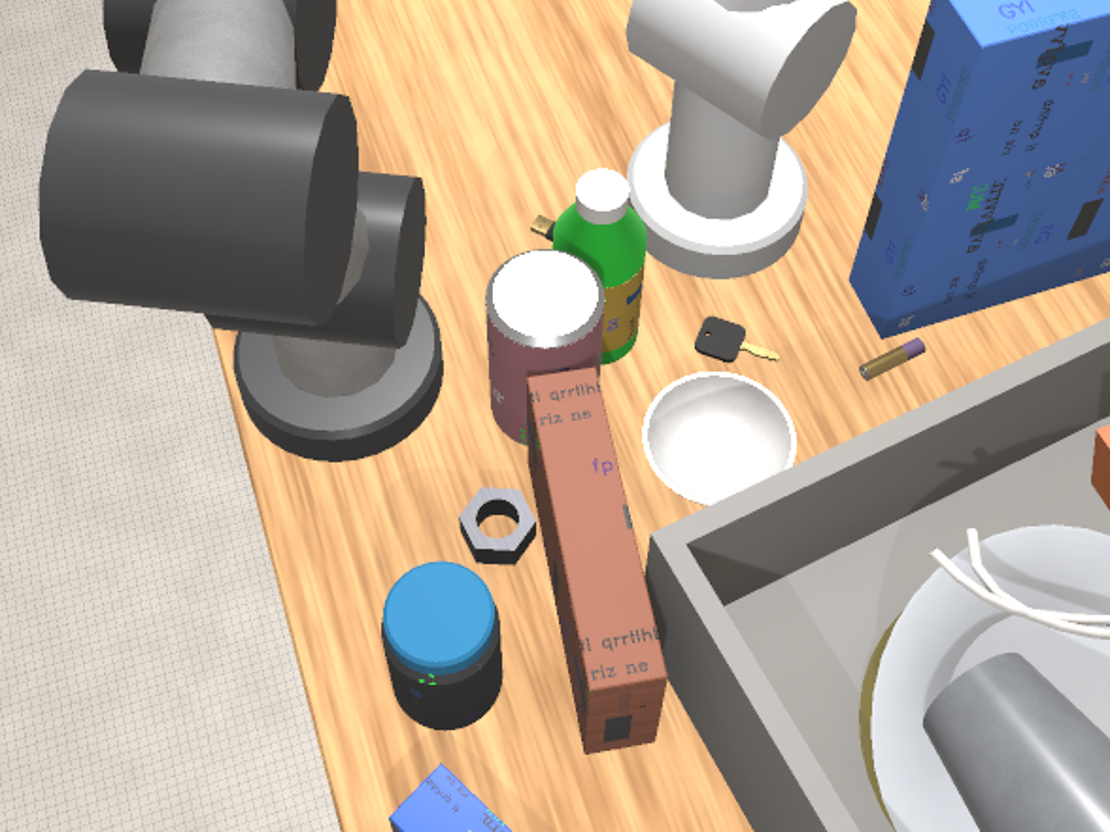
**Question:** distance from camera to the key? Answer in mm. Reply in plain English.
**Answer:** The depth is 948 mm.

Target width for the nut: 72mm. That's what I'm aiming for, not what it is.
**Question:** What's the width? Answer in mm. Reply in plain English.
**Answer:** Close to 43 mm.

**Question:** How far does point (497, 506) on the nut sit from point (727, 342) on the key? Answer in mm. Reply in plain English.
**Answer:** approx 186 mm

